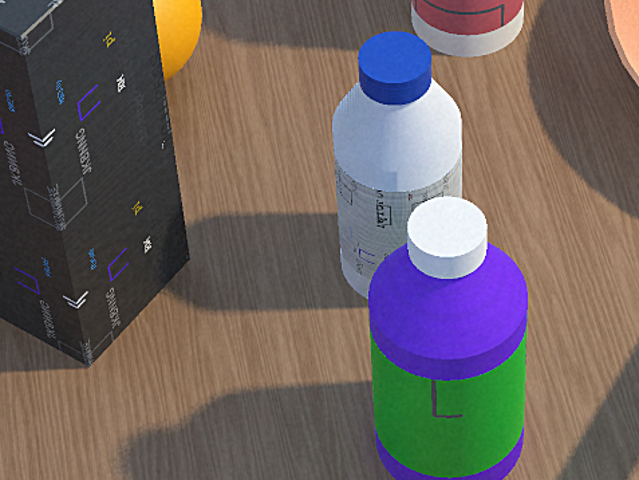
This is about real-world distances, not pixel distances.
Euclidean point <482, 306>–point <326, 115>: 24.1 cm.
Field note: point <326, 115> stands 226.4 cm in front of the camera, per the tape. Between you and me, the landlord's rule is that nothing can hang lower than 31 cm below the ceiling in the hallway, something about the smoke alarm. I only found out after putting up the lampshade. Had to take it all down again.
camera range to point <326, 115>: 226.4 cm.
